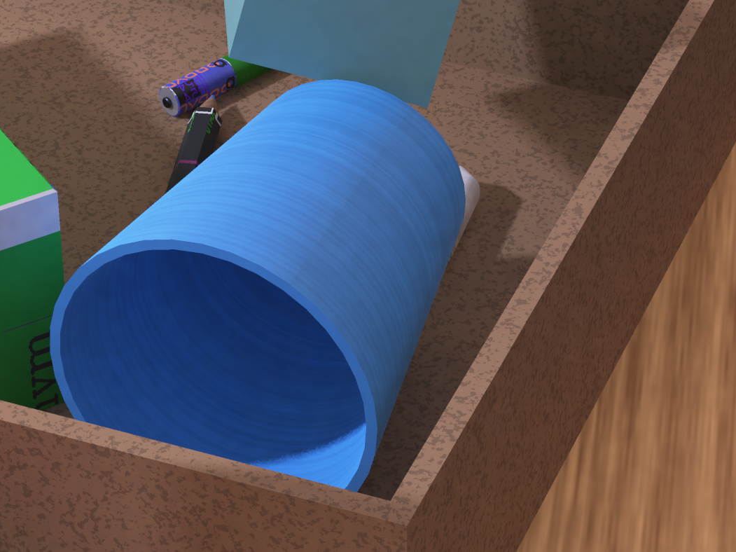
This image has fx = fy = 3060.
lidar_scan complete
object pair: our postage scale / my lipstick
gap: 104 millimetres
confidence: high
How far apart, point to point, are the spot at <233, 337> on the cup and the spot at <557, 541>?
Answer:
Approximately 109 millimetres.
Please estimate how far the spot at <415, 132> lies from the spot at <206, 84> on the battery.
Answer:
About 152 millimetres apart.
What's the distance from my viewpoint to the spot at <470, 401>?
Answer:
Roughly 736 millimetres.
